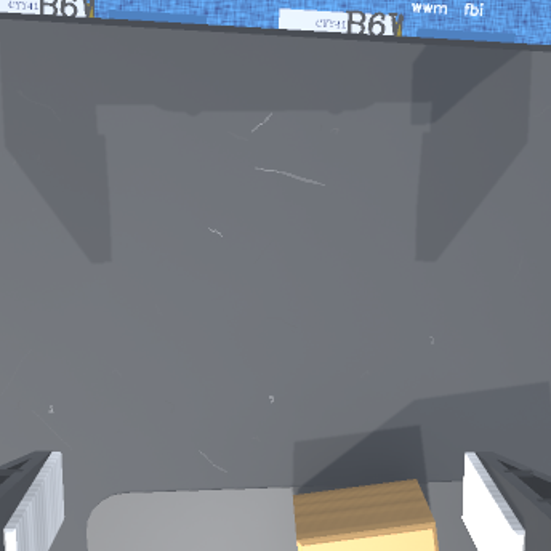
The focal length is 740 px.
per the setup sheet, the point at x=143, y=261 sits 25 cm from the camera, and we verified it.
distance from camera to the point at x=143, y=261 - 25 cm
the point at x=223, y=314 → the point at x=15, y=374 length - 8 cm
